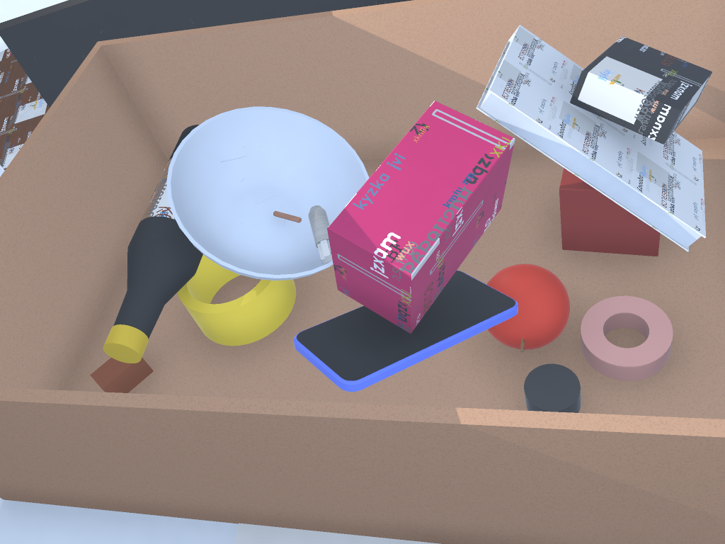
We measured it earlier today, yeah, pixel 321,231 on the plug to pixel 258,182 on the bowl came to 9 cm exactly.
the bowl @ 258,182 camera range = 54 cm
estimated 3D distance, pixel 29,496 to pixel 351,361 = 27 cm
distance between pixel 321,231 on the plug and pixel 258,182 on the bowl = 9 cm
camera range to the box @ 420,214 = 37 cm
